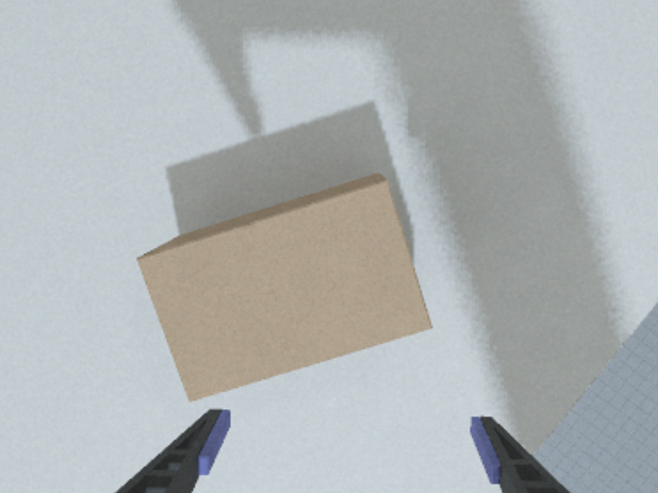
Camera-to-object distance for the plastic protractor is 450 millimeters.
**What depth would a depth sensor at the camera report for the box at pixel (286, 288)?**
233 millimeters

